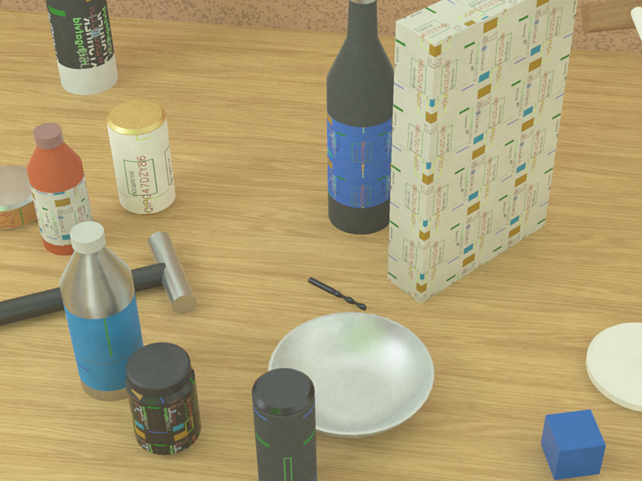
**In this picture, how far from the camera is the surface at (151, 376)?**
1.042 m.

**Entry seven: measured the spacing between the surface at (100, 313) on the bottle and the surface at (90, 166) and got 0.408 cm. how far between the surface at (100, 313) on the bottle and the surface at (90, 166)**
0.408 cm can't be right. It looks like about 0.408 m.

